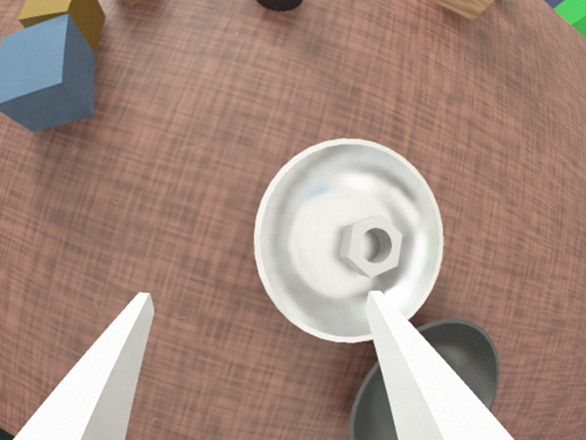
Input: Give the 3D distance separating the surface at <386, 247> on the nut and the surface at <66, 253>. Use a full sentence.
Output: Between the surface at <386, 247> on the nut and the surface at <66, 253>, the distance is 20 centimeters.
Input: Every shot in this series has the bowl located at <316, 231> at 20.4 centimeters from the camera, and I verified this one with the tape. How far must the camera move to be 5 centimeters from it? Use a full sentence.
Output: It works out to 15.4 centimeters.
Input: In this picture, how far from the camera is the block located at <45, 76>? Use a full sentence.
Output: The distance between the lens and the block located at <45, 76> is 13.5 centimeters.
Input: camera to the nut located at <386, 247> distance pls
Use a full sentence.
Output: The distance between the lens and the nut located at <386, 247> is 20 centimeters.
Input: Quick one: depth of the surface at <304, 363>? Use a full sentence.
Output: The camera is separated from the surface at <304, 363> by 20 centimeters.
